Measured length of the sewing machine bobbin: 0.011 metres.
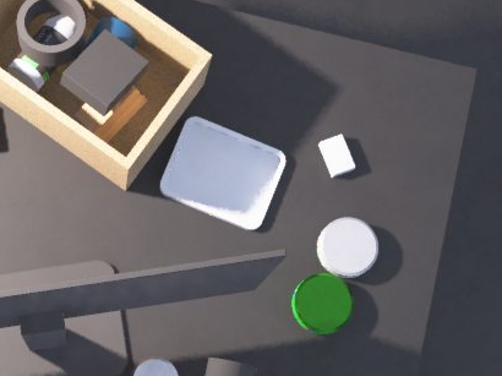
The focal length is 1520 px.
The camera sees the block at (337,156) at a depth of 2.24 metres.
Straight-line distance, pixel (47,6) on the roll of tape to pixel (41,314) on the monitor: 0.49 metres.
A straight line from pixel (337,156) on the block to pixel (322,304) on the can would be 0.22 metres long.
